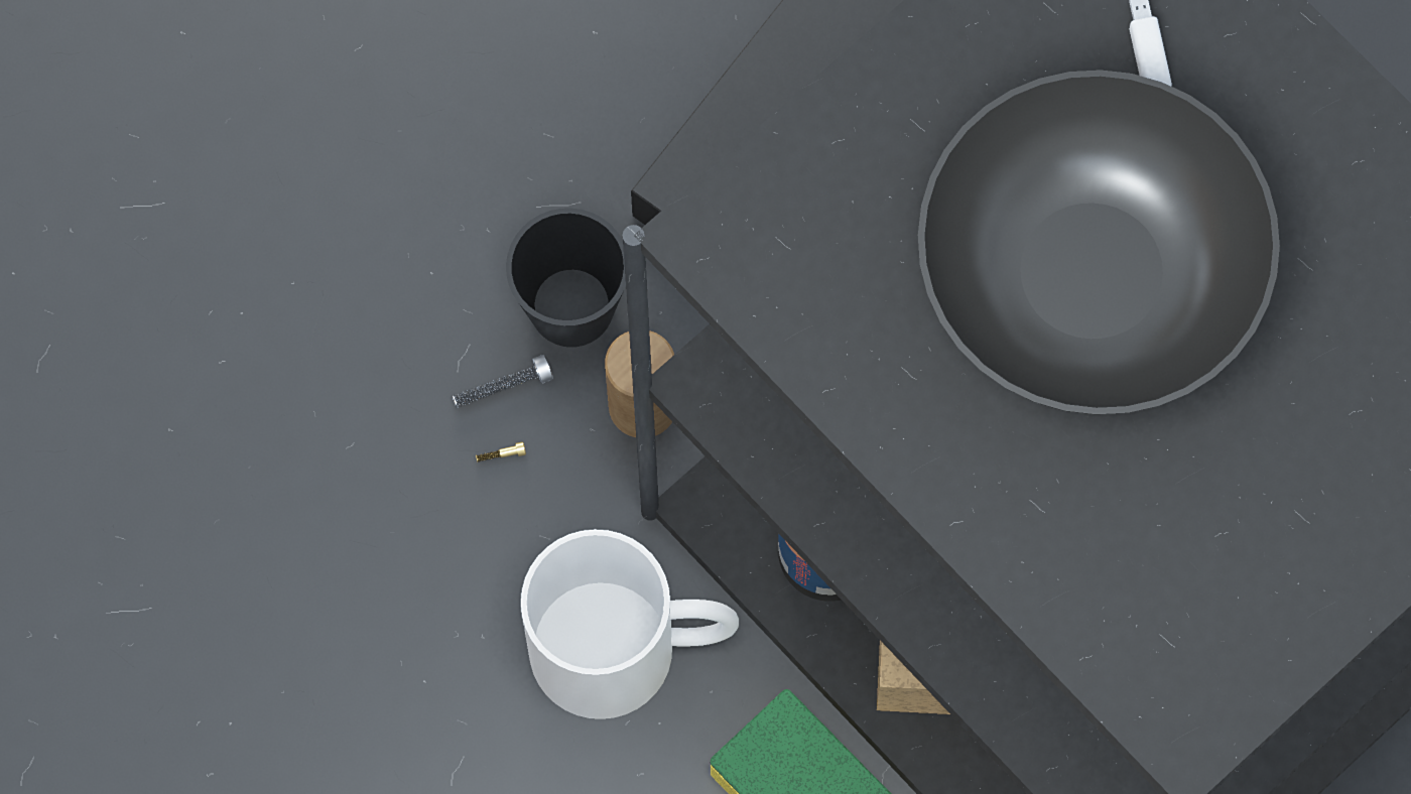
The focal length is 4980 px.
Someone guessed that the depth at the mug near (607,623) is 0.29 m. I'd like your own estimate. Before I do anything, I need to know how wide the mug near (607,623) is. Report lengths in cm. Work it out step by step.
Distance from the camera ≈ 267.3 cm
Edges: (534, 673), (662, 573)
Span in the image = √((662 - 534)² + (673 - 573)²) = 162 px
Actual span = distance from the camera × span in the image / focal length = 267.3 × 162 / 4980 = 8.7 cm
